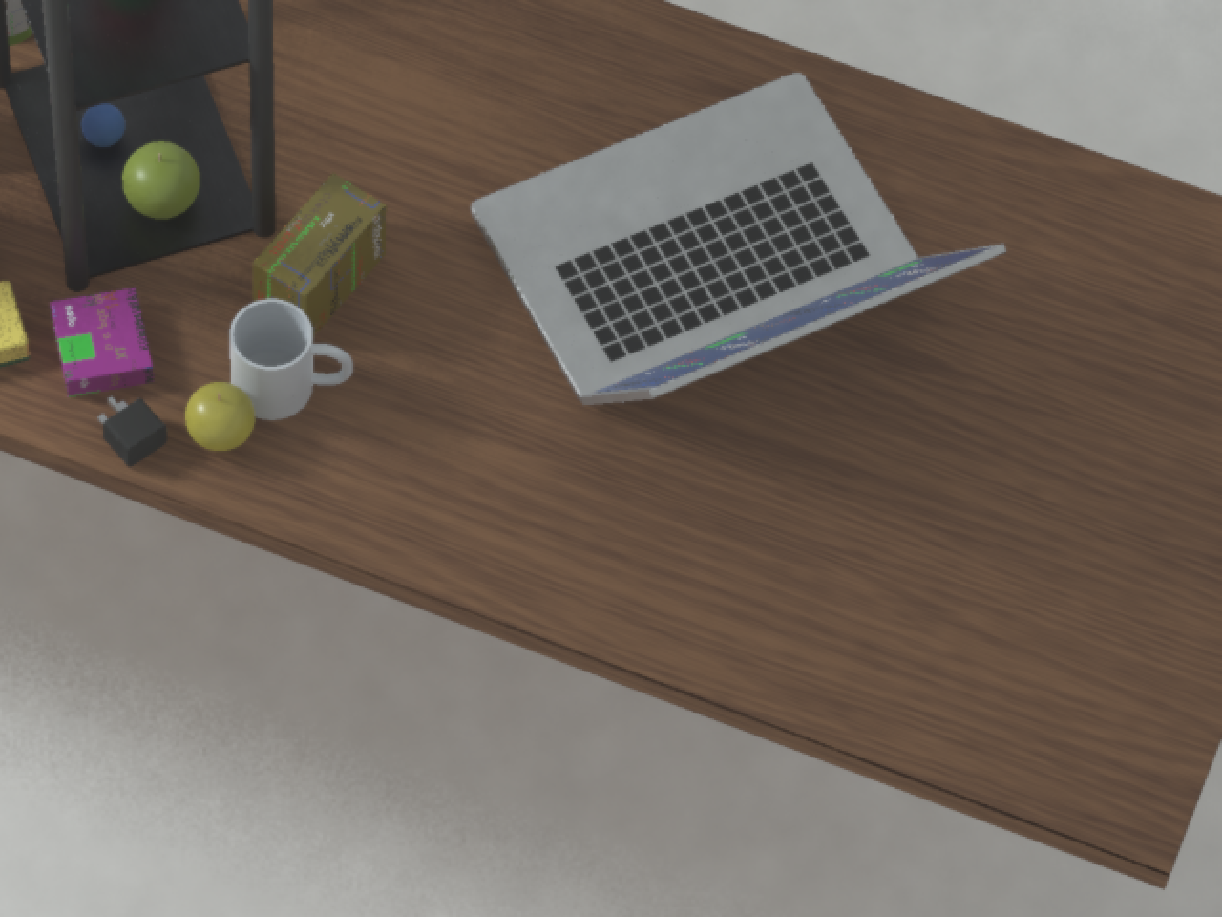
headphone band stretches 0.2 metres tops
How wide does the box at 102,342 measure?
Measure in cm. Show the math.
Distance from the camera ≈ 437.6 cm
Edges: (59, 349), (144, 334)
Size in the image = √((144 - 59)² + (349 - 334)²) = 86 px
Focal length ≈ 4930 px
True size = distance from the camera × size in the image / focal length = 437.6 × 86 / 4930 = 7.6 cm
